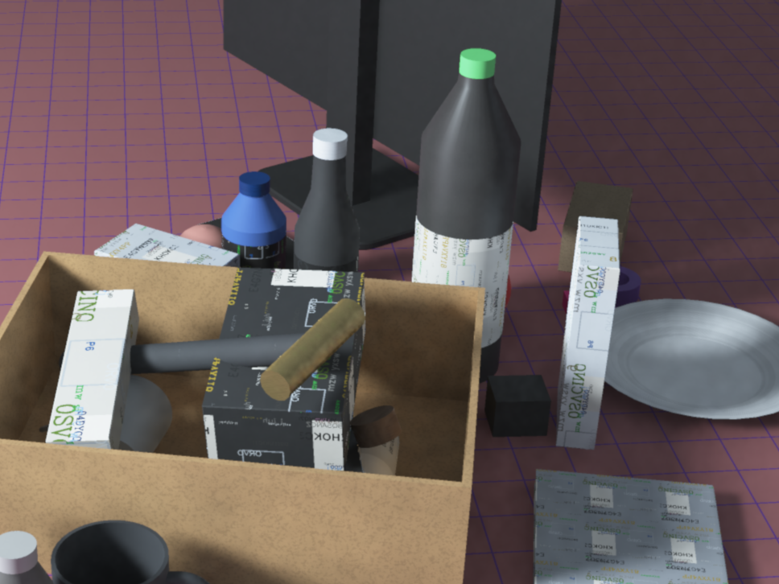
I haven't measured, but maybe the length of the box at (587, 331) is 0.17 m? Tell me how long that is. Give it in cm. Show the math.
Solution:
Distance from the camera ~ 139.3 cm
Edge pixels: (573, 447), (602, 219)
Apparent span = sqrt((602 - 573)**2 + (447 - 219)**2) = 230 px
Focal length ~ 1590 px
True span = distance from the camera * apparent span / focal length = 139.3 * 230 / 1590 = 20.2 cm
